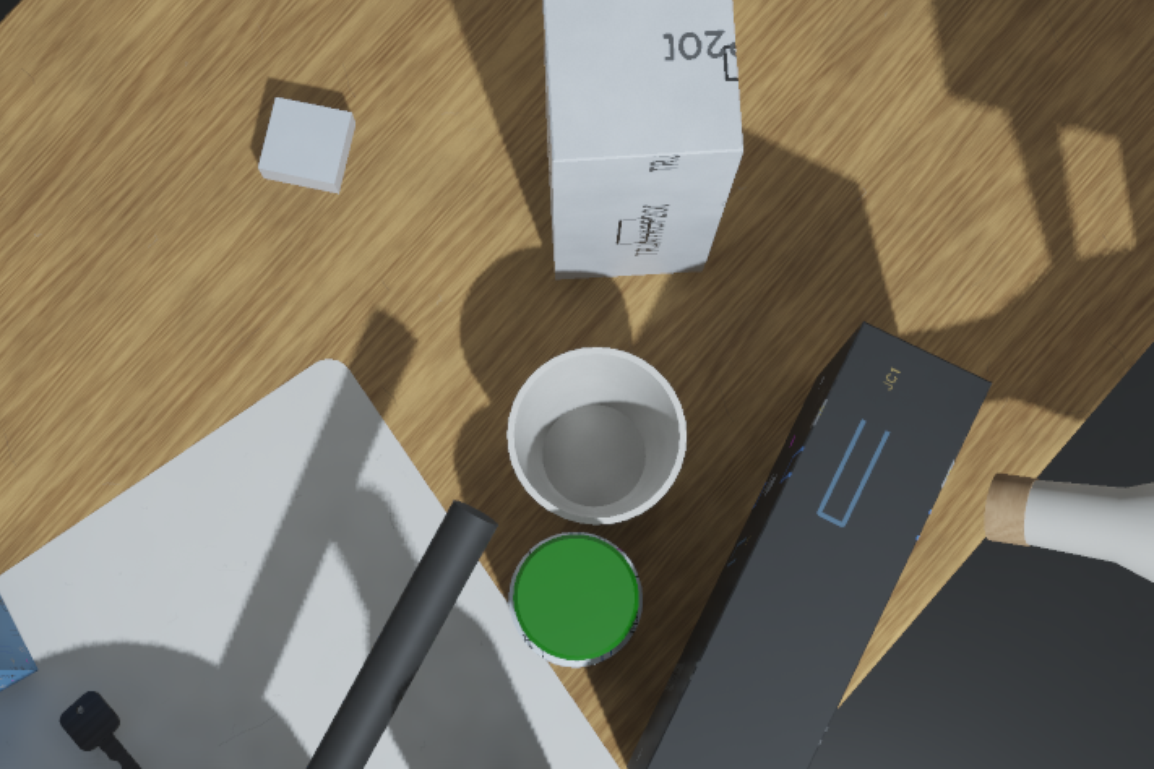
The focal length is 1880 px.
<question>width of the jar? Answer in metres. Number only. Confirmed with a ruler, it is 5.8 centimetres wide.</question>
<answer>0.058</answer>
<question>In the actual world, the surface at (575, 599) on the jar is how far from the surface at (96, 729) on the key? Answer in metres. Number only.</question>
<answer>0.261</answer>
